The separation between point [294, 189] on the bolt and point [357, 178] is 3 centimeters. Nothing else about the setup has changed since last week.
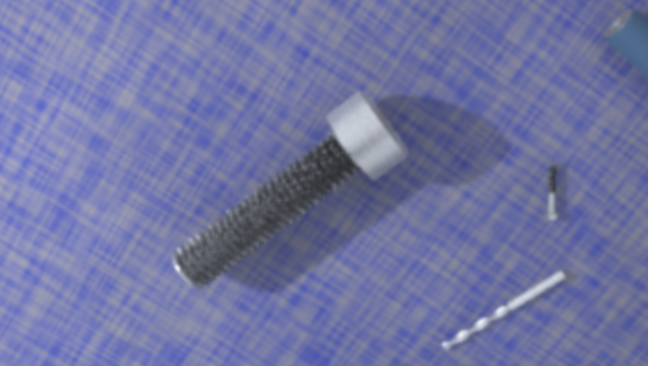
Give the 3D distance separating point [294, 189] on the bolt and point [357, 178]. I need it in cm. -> It's 3 centimeters.
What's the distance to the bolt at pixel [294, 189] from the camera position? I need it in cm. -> It's 24 centimeters away.
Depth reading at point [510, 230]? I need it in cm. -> The camera is 26.5 centimeters from point [510, 230].
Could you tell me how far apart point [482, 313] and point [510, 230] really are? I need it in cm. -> I get 3.4 centimeters.
